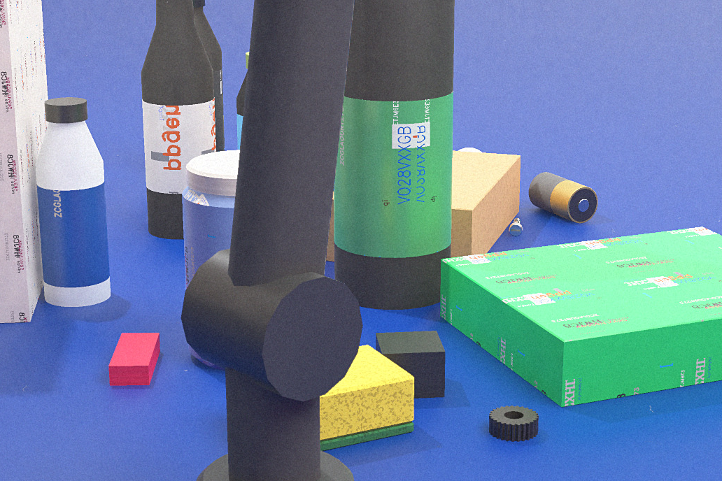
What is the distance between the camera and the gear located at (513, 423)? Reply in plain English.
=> The gear located at (513, 423) sits about 34.7 inches away.
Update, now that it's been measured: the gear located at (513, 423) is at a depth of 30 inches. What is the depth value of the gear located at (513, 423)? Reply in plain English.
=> I'll go with the given 30 inches.
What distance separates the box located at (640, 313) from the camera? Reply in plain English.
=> It's 32.8 inches away.
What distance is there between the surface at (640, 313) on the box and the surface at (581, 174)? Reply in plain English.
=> 18.5 inches
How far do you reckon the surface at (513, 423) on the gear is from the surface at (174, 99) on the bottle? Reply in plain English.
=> Straight line: 16.8 inches.
